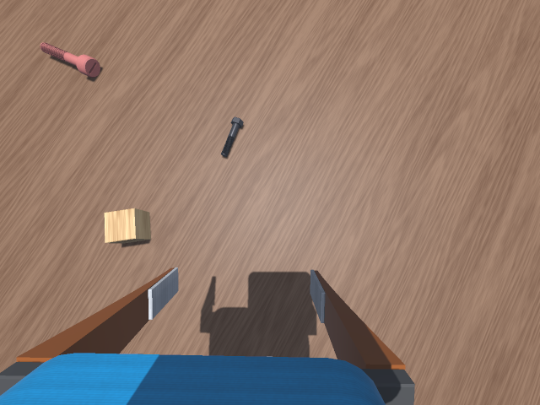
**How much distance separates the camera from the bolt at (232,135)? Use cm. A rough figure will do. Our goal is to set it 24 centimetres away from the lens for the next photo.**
approximately 28 centimetres

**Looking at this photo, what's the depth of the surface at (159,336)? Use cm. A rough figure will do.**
approximately 25 centimetres

